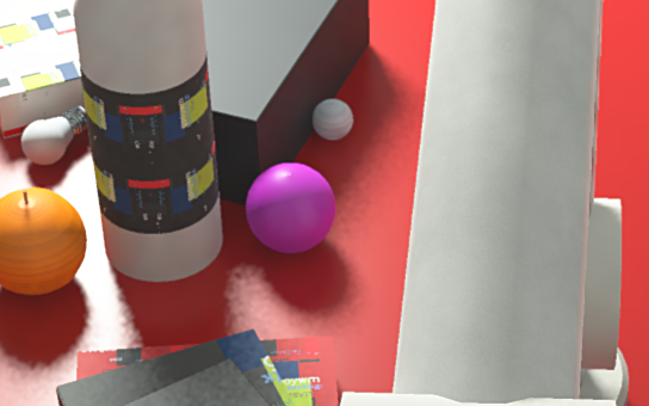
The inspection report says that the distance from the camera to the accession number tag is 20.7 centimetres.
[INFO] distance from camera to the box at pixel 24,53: 159.6 centimetres
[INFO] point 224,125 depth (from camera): 148.4 centimetres
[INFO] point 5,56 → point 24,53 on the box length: 1.3 centimetres
